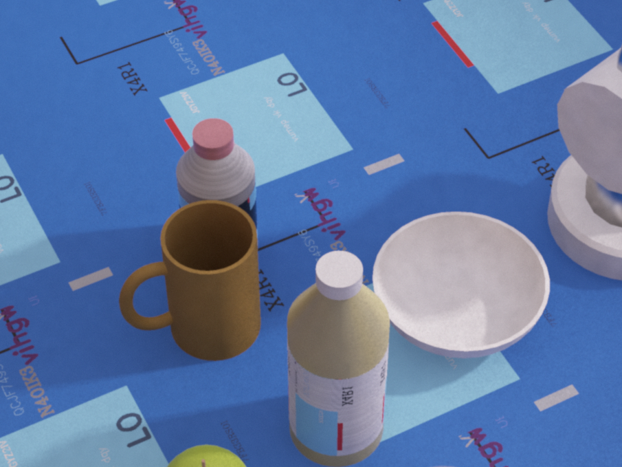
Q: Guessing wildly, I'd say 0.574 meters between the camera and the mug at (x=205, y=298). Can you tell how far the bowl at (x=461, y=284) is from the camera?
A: approx. 1.239 meters
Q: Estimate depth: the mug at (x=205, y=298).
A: approx. 1.14 meters
